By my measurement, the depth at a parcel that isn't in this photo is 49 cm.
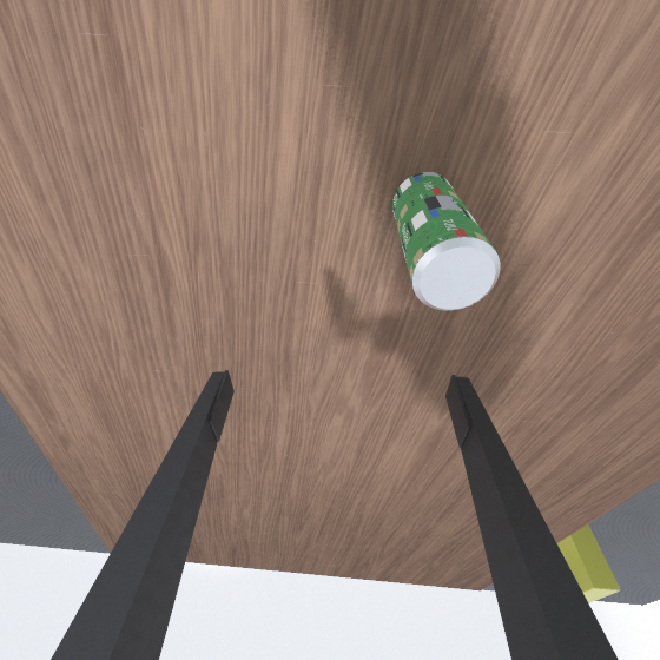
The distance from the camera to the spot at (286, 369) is 46.9 cm.
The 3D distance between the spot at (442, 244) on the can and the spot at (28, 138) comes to 35.2 cm.
